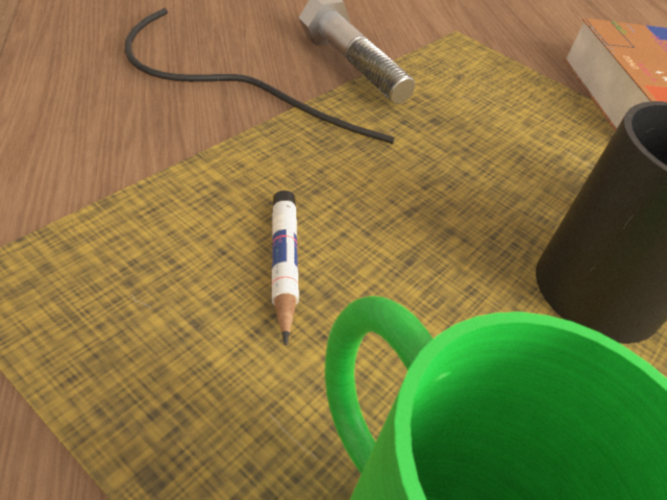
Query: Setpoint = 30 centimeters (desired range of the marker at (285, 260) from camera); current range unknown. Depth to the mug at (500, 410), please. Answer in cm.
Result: 16.4 centimeters
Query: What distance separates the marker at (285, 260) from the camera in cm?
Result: 26.7 centimeters
